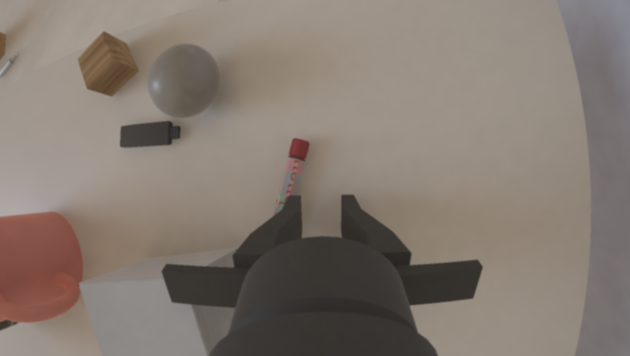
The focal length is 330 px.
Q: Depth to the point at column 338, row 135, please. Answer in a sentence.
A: The point at column 338, row 135 sits about 177 millimeters away.
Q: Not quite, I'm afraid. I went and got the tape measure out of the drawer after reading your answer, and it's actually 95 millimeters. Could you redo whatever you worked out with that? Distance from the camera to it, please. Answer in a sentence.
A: The depth is 95 millimeters.
